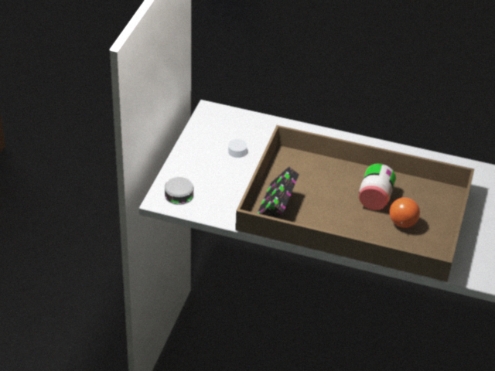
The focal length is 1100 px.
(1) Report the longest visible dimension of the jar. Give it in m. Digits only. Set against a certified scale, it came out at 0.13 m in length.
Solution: 0.13
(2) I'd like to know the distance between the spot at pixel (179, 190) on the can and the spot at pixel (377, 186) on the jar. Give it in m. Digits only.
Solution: 0.55
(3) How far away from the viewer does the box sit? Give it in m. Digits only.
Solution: 3.01
